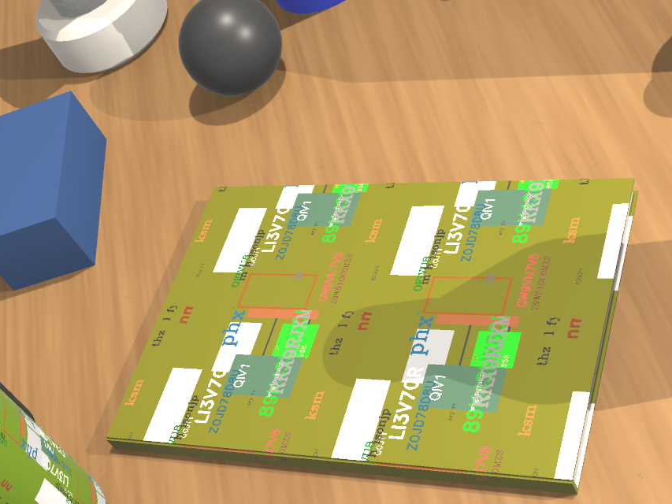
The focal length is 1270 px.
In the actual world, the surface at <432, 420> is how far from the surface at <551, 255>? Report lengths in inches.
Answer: About 3.6 inches
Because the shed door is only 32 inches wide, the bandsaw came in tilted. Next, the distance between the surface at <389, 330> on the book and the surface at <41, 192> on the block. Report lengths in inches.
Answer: About 8.4 inches
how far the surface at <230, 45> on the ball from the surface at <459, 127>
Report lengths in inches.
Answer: About 5.2 inches
